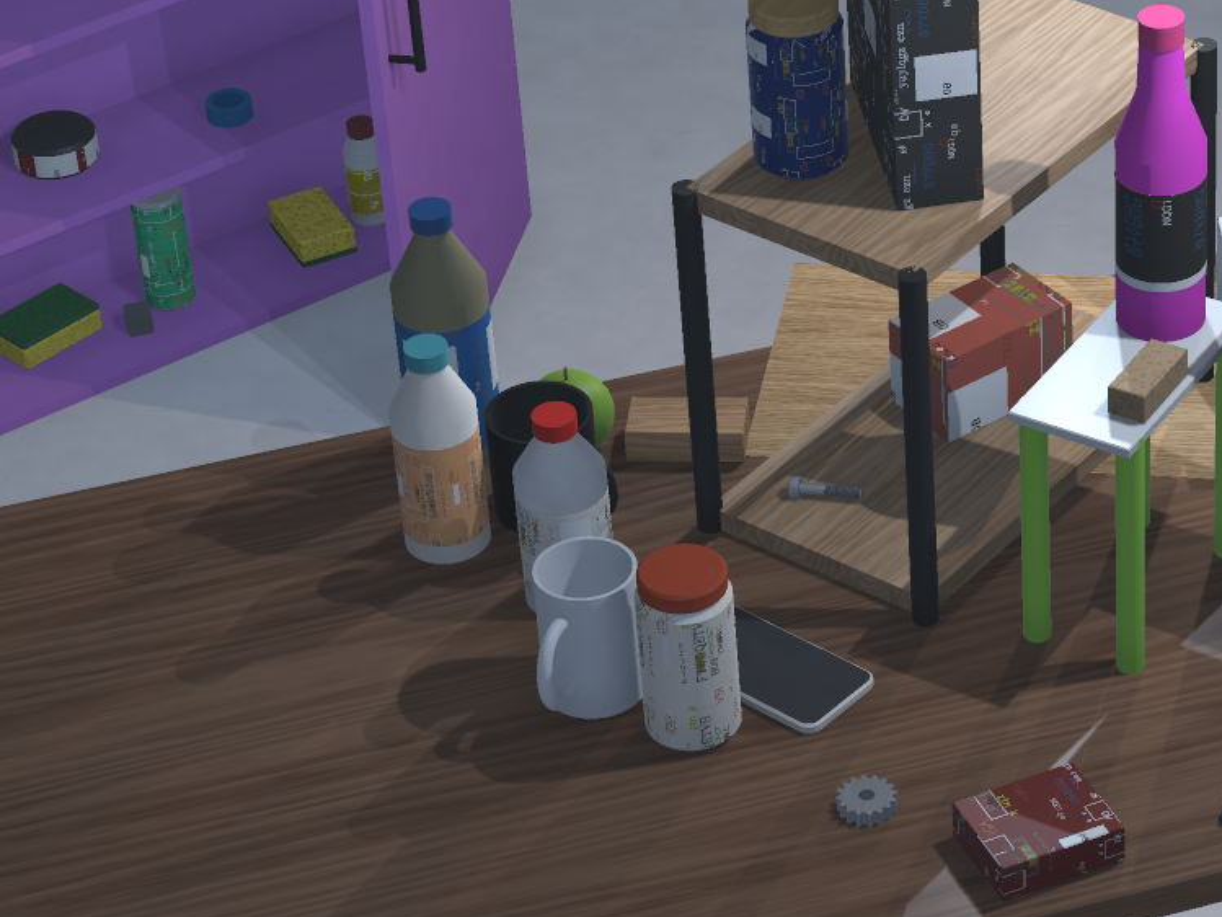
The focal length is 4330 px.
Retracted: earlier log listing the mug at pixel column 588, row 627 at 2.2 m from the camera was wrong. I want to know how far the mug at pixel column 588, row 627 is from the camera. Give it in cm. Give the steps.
Actual span ≈ 6.6 cm
Edges: (539, 629), (635, 625)
Span in the image = √((635 − 539)² + (629 − 625)²) = 96 px
Depth = focal length × actual span / span in the image = 4330 × 6.6 / 96 = 297.7 cm
